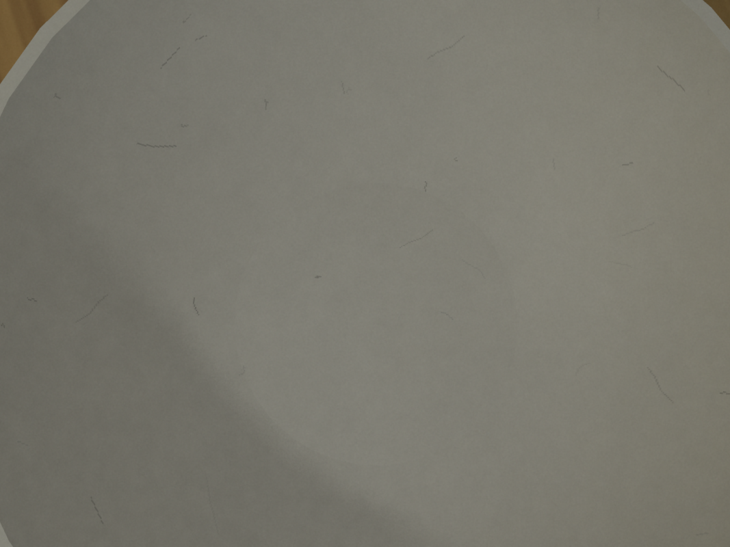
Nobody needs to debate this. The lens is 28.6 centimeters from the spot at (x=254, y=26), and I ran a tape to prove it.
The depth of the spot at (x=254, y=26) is 28.6 centimeters.
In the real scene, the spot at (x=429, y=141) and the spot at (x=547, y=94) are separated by 3.9 centimeters, point to point.
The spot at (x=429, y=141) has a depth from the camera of 31.4 centimeters.
